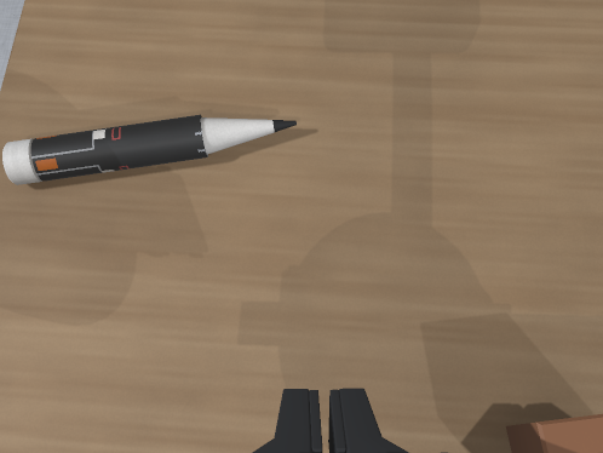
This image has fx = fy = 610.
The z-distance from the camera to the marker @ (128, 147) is 9.5 inches.
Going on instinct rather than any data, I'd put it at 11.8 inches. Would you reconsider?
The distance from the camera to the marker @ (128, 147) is 9.5 inches.
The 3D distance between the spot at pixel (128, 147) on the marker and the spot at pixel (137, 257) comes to 1.7 inches.
